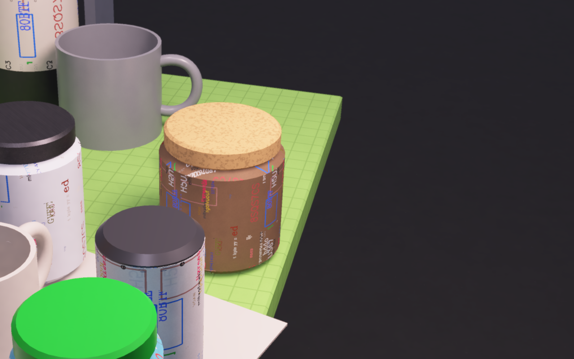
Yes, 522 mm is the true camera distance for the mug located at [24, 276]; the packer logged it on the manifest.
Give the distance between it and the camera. 522 mm
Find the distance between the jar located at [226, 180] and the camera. 619 mm
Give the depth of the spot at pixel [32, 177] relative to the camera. 590 mm
